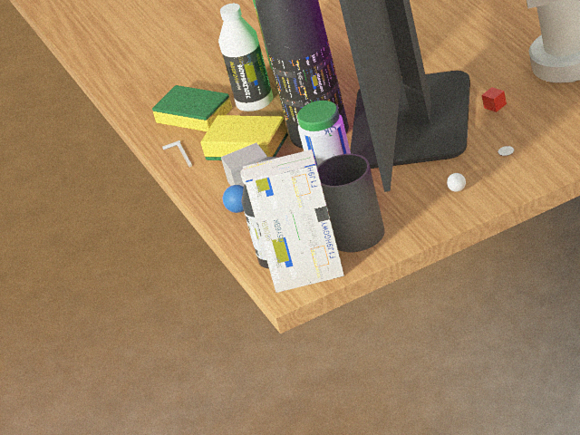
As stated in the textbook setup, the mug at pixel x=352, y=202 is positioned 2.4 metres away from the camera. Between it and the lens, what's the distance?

2.4 metres.

